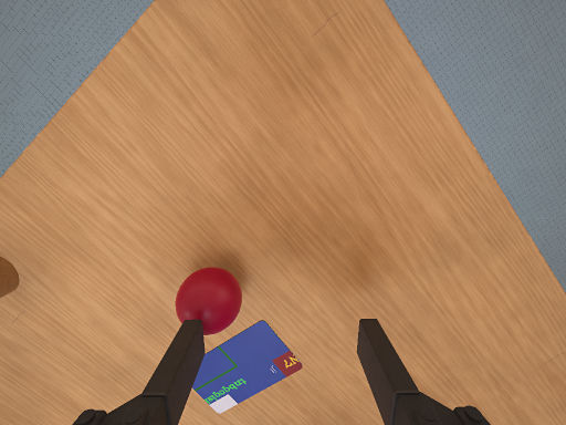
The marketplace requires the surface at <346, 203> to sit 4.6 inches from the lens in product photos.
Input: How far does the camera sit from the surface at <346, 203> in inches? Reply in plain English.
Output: The depth at the surface at <346, 203> is 6 inches.
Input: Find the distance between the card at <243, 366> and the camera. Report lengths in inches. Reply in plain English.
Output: The distance between the lens and the card at <243, 366> is 7.3 inches.
